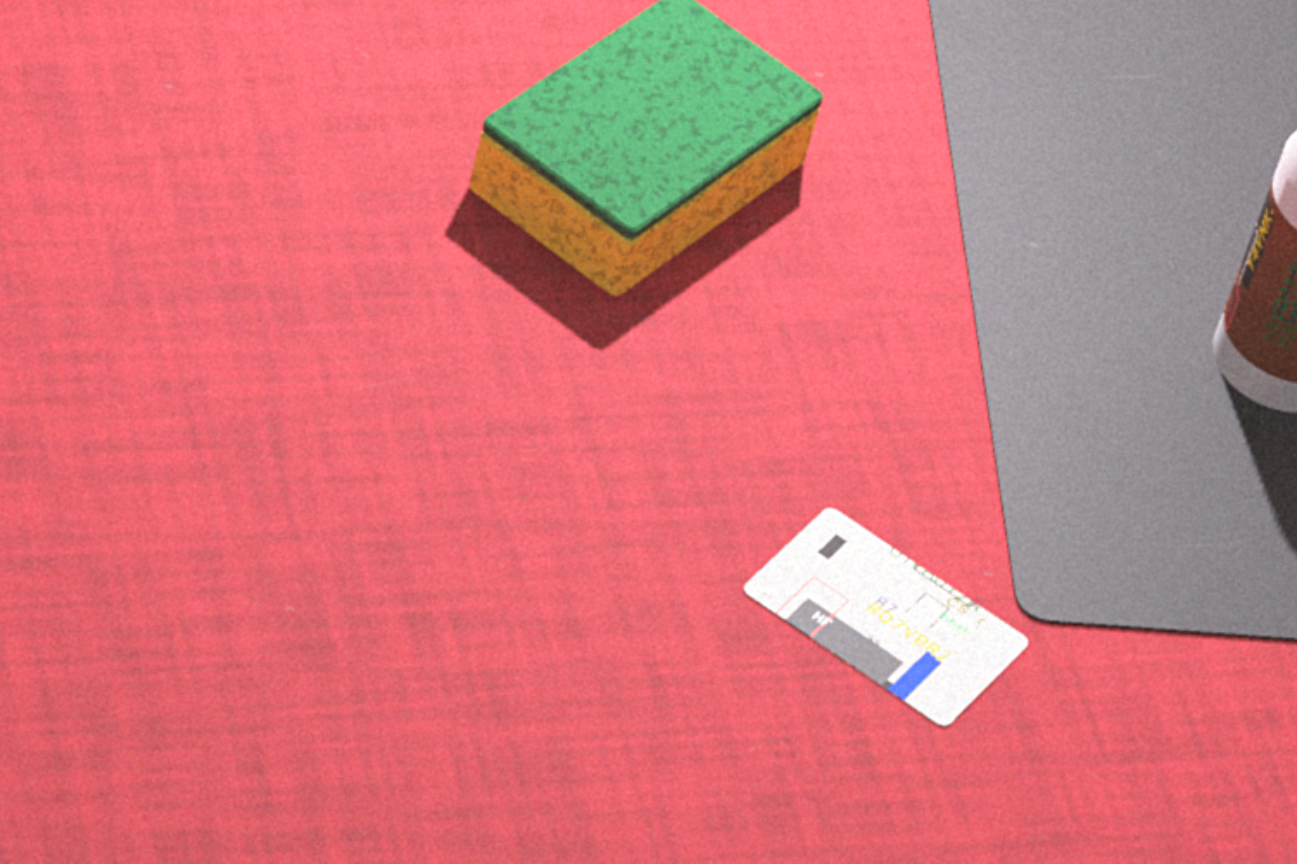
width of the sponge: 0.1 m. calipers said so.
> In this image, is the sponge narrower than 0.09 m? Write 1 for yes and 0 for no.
0
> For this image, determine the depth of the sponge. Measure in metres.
Approx. 2.55 m.
